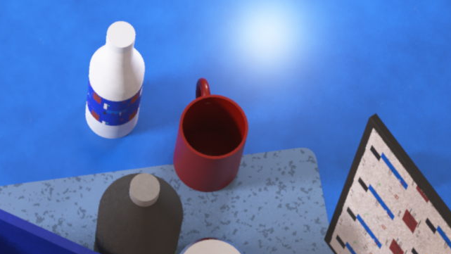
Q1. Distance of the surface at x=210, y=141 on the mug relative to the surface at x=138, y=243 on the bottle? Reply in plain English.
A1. Straight-line distance, the surface at x=138, y=243 on the bottle to the surface at x=210, y=141 on the mug: 33 cm.

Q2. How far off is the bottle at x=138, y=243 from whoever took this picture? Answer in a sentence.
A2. The camera is separated from the bottle at x=138, y=243 by 265 cm.

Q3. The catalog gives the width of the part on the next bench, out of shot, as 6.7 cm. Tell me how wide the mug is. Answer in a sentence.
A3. The width of the mug is 7 cm.

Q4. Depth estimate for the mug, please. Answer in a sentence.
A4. The camera sees the mug at a depth of 295 cm.

